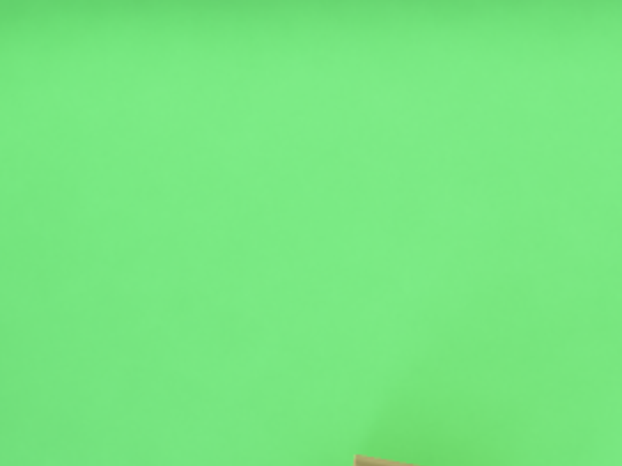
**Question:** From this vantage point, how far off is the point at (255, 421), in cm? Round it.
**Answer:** 23

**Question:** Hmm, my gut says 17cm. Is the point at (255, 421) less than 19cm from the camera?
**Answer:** no

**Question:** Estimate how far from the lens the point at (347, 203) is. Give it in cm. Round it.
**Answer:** 22

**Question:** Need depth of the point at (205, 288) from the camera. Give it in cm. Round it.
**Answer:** 22

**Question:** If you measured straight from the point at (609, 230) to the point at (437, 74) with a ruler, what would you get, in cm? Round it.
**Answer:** 5

